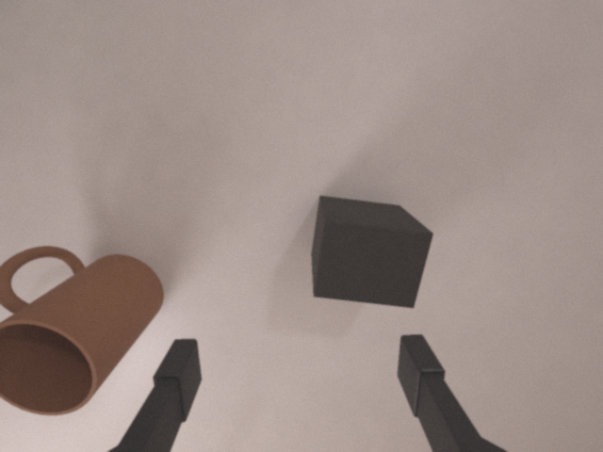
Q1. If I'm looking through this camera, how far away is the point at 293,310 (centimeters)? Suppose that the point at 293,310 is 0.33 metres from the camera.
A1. 33 cm

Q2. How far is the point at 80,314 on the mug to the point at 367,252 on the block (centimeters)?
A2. approximately 20.9 cm

